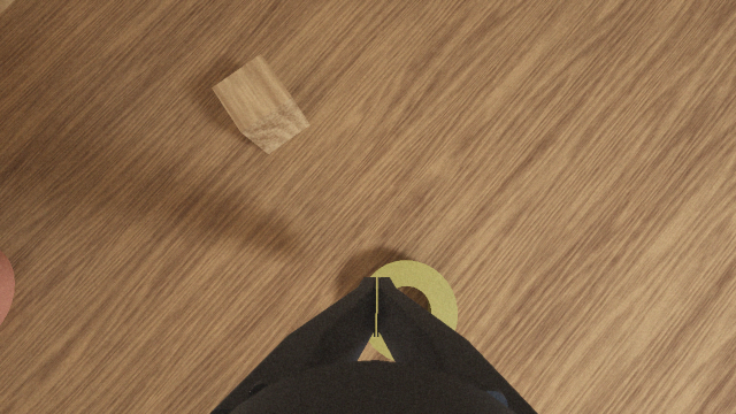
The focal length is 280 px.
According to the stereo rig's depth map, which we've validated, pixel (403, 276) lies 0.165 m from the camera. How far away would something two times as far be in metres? 0.33
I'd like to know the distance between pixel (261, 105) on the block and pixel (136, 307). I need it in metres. 0.166
